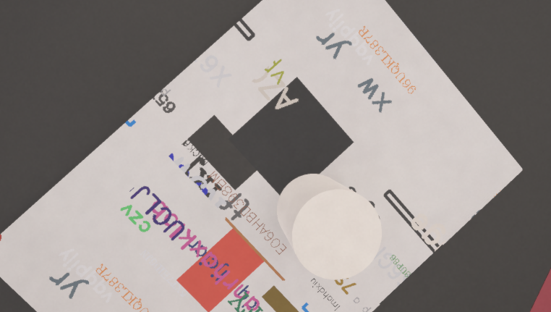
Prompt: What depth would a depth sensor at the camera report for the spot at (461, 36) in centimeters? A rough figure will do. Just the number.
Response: 25

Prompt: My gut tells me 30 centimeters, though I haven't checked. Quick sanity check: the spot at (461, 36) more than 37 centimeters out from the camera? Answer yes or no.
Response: No.

